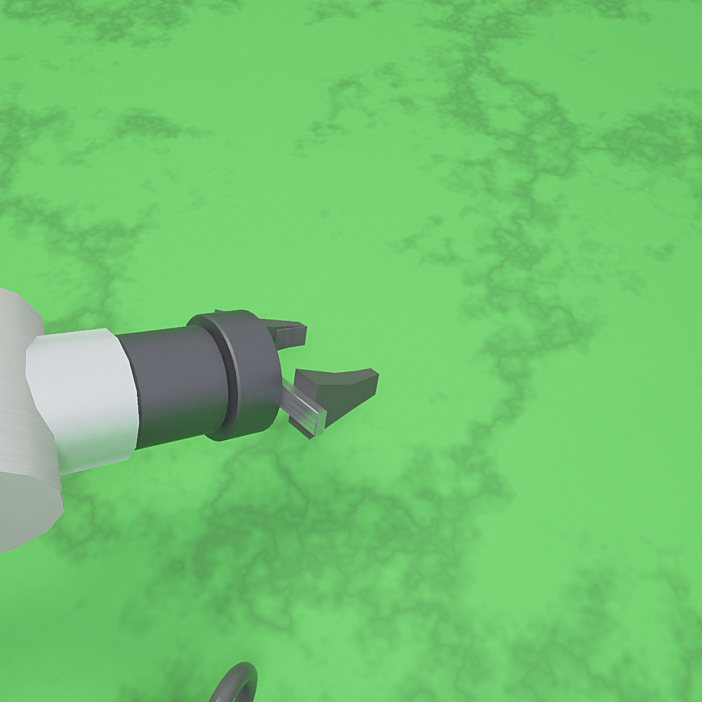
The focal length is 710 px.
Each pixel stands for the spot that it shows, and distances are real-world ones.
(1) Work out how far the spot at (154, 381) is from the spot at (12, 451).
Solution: 7.4 centimetres
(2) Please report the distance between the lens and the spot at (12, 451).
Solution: 26.3 centimetres
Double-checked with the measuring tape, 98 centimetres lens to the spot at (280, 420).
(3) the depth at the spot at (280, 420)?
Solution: 98 centimetres
